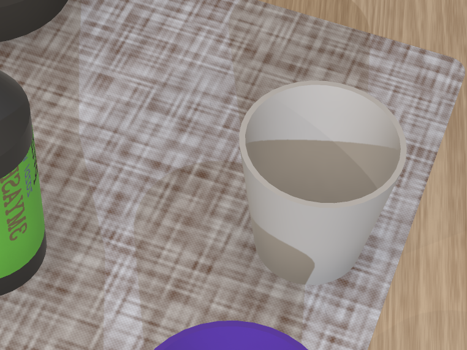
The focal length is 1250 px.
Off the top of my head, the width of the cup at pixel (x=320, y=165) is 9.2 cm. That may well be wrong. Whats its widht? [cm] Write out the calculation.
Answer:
Depth ≈ 61.1 cm
Opposite edges: (239, 142), (380, 213)
Size in pixels = √((380 - 239)² + (213 - 142)²) = 158 px
Real size = depth × size in pixels / focal length = 61.1 × 158 / 1250 = 7.7 cm
